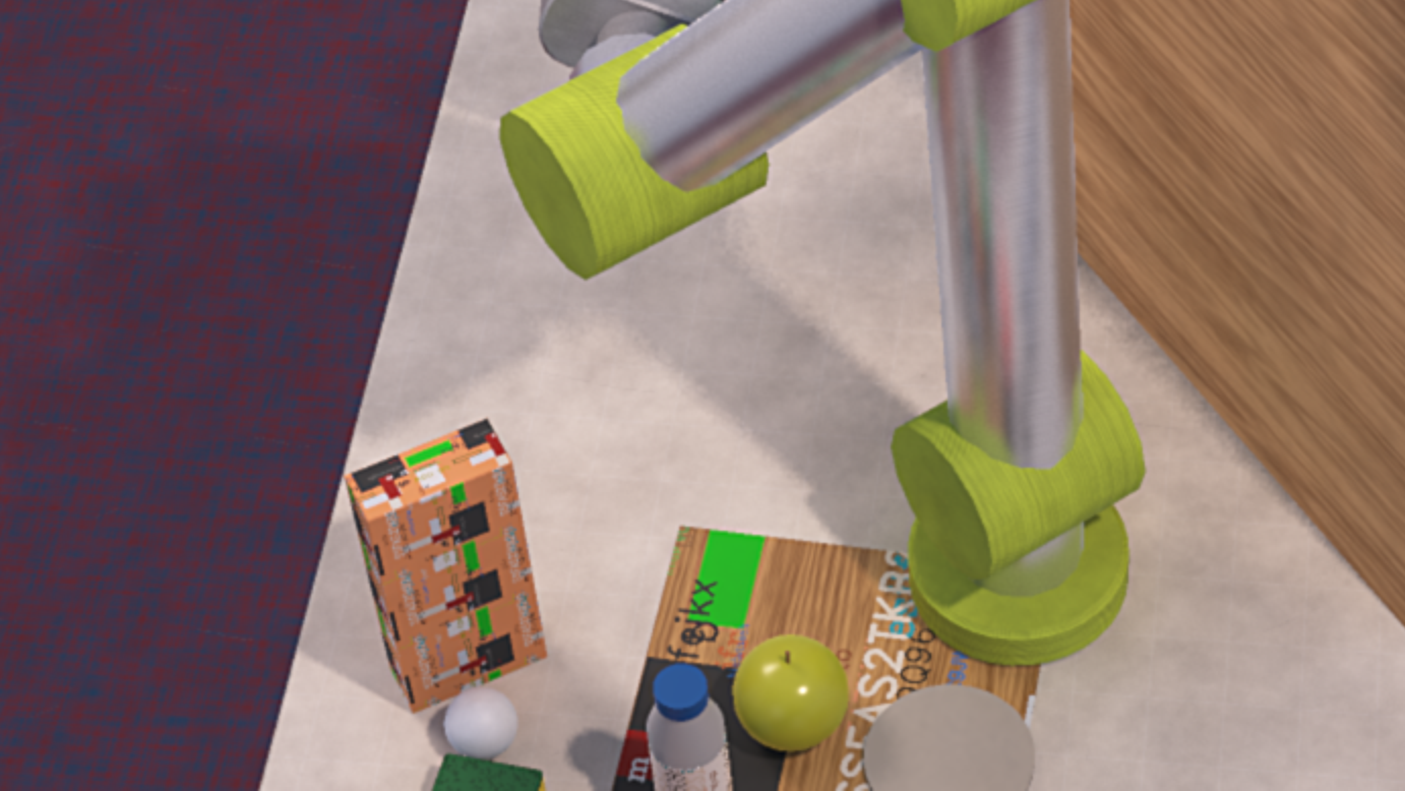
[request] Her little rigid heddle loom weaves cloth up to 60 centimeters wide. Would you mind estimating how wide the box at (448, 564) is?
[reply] For the box at (448, 564), the width is 10 centimeters.
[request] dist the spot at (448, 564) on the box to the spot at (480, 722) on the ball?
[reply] Between the spot at (448, 564) on the box and the spot at (480, 722) on the ball, the distance is 10 centimeters.
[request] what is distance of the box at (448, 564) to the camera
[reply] The range from the camera to the box at (448, 564) is 208 centimeters.
